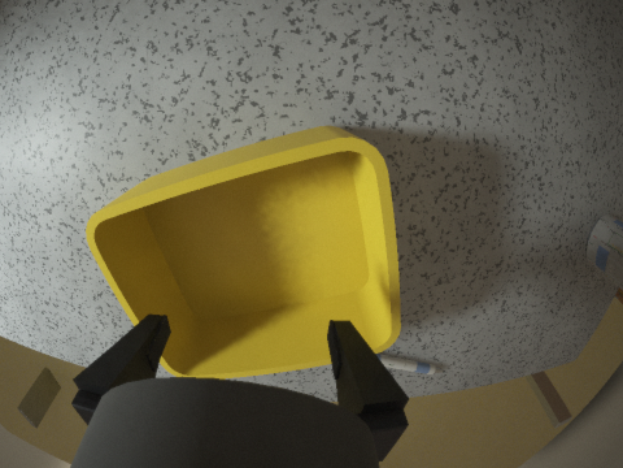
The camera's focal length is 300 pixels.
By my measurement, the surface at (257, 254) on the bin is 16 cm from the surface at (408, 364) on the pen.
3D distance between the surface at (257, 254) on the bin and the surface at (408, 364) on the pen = 16 cm
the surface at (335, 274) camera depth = 19 cm
